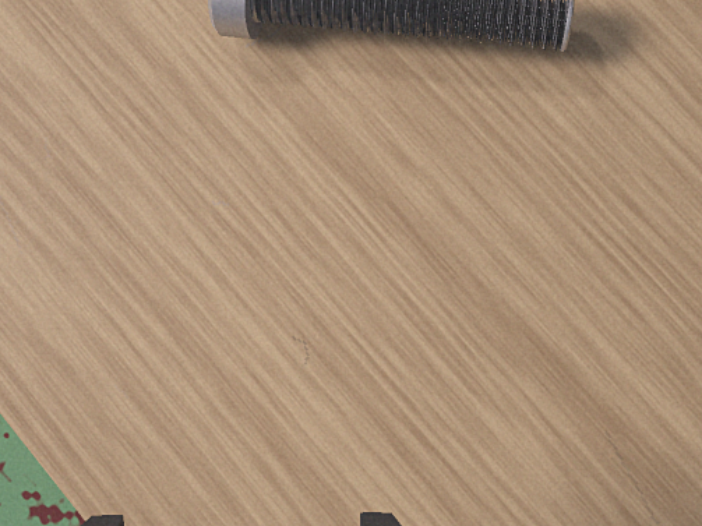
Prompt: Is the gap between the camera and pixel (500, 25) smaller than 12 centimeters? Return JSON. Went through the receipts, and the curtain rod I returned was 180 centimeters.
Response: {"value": false}

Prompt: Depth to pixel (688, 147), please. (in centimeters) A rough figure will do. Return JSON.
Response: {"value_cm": 15}

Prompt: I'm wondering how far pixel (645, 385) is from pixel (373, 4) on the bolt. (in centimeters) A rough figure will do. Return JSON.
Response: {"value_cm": 8}

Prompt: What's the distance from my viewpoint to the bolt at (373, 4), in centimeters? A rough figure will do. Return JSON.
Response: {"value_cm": 15}

